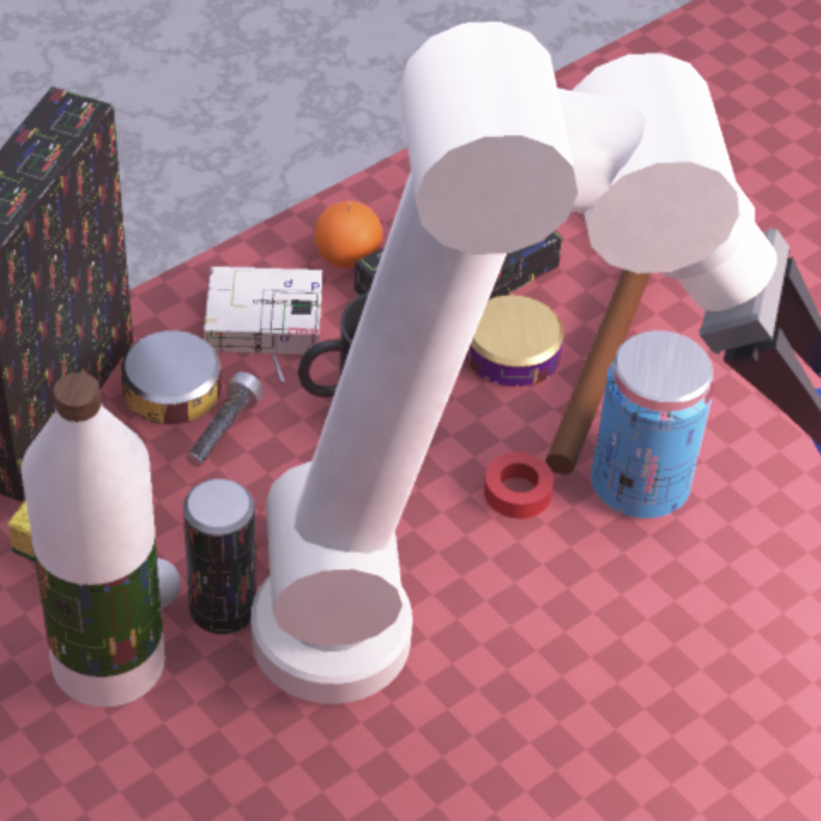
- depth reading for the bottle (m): 1.41
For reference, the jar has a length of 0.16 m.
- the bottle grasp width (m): 0.09
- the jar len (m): 0.16
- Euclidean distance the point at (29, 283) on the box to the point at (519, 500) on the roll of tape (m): 0.44
